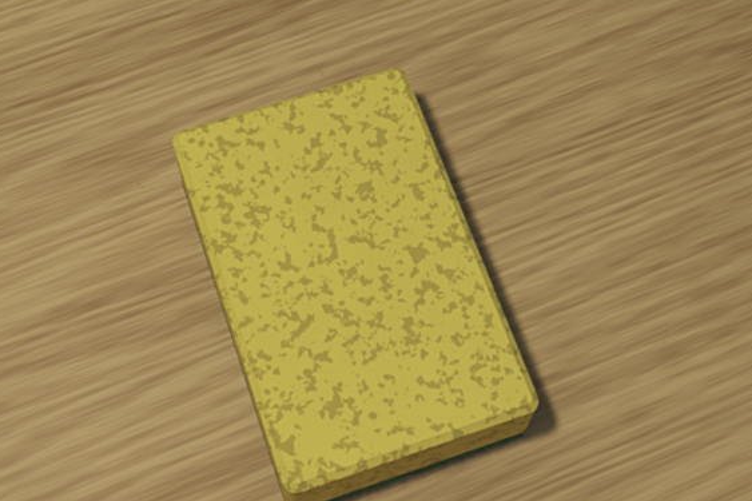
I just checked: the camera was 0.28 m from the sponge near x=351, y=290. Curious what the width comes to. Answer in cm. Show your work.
Distance from the camera ≈ 28.0 cm (your figure)
Edge pixels: (229, 326), (475, 244)
Size in the image = √((475 - 229)² + (326 - 244)²) = 259 px
Focal length ≈ 1410 px
True size = distance from the camera · size in the image / focal length = 28.0 · 259 / 1410 = 5.1 cm
